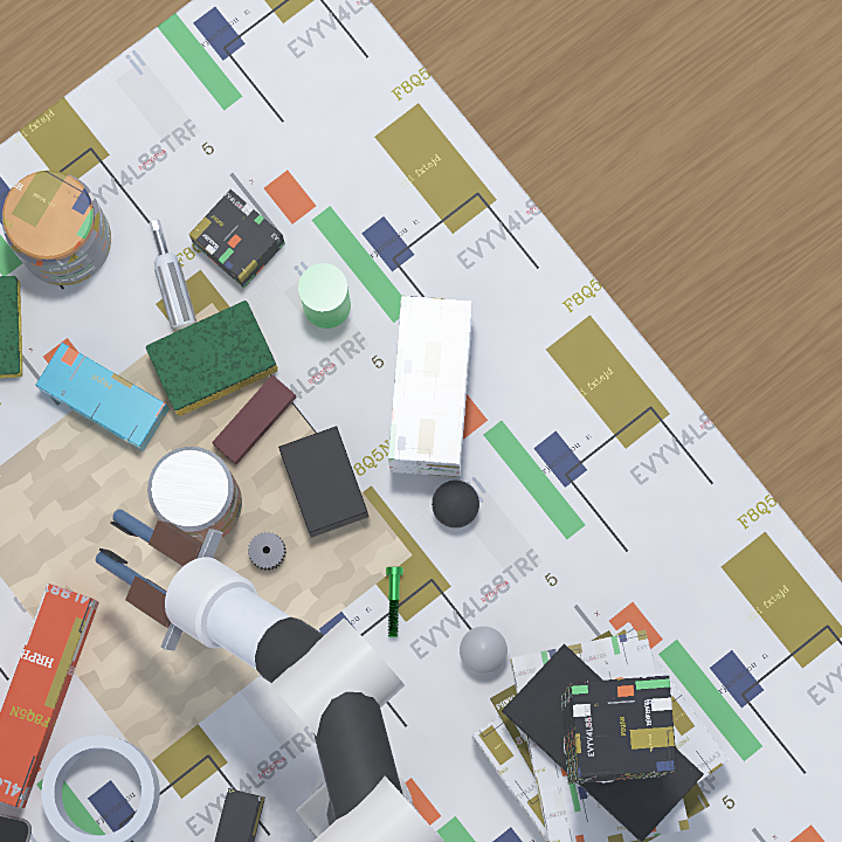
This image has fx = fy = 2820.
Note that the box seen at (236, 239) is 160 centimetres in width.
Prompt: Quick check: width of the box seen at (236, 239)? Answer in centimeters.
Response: I think there's been a mix-up: it looks like 7 centimetres, not 160 centimetres.

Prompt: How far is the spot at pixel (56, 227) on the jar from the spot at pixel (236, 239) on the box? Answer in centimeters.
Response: 17 centimetres

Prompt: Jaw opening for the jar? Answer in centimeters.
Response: I'd put it at 8 centimetres.

